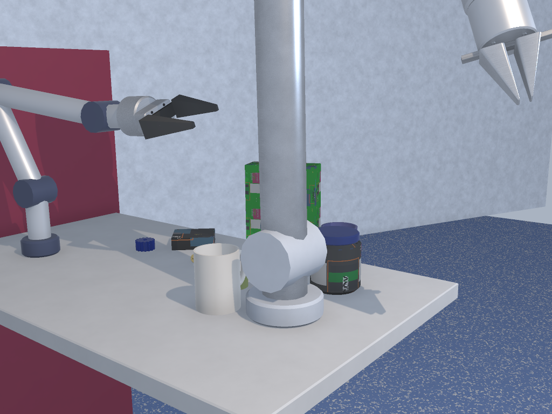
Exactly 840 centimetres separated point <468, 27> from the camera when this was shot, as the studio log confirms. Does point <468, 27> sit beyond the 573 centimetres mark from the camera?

yep

